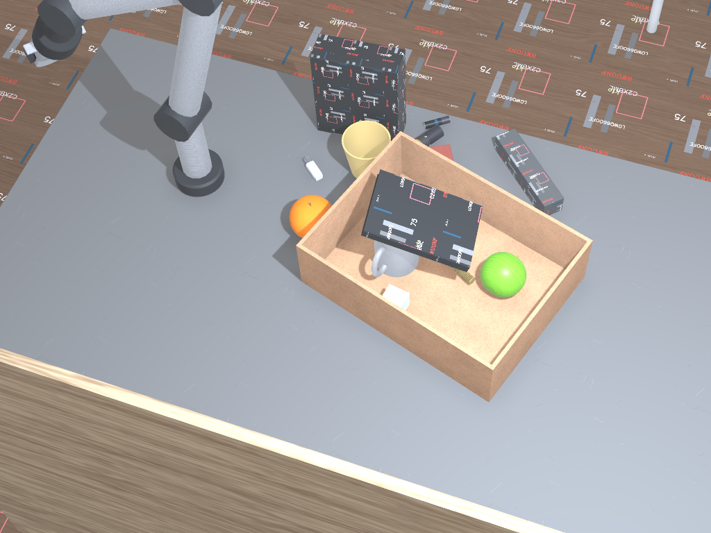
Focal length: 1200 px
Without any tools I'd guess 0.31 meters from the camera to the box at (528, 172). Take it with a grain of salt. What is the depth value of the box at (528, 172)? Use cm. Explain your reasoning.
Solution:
Actual span ≈ 5.2 cm
Edge pixels: (517, 181), (540, 164)
Span in the image = √((540 - 517)² + (181 - 164)²) = 29 px
Distance = focal length × actual span / span in the image = 1200 × 5.2 / 29 = 215.2 cm
